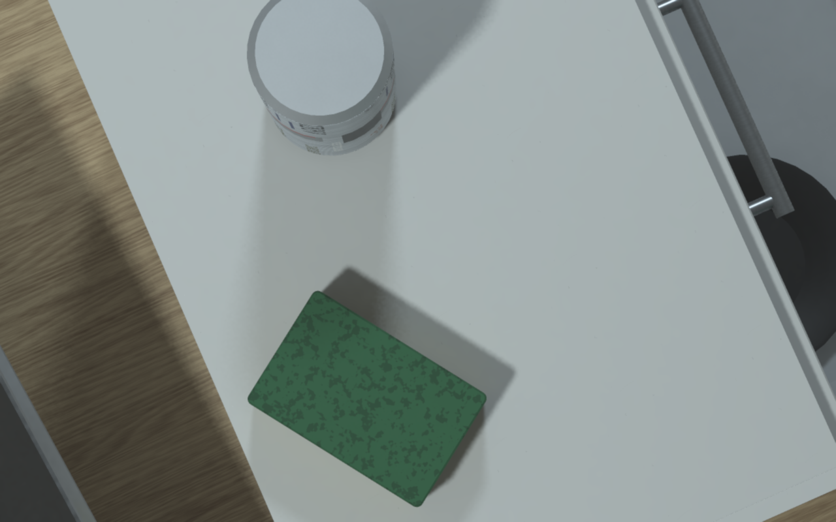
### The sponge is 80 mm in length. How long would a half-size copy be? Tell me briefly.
That would be 40 mm.

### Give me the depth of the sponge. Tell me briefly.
Depth: 778 mm.

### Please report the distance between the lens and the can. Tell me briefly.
The depth is 718 mm.

